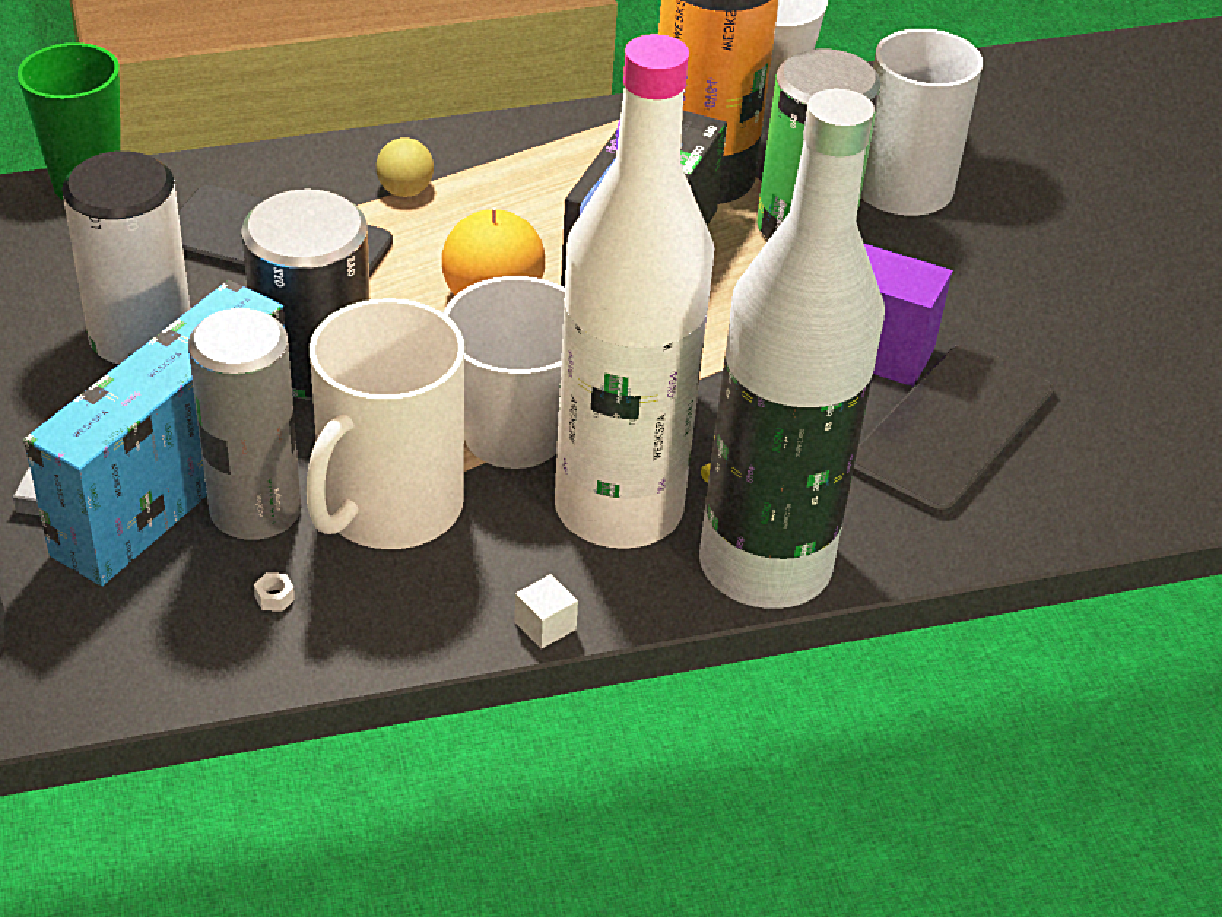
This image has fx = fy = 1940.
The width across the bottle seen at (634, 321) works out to 7 cm.
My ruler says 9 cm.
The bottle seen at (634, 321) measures 9 cm across.
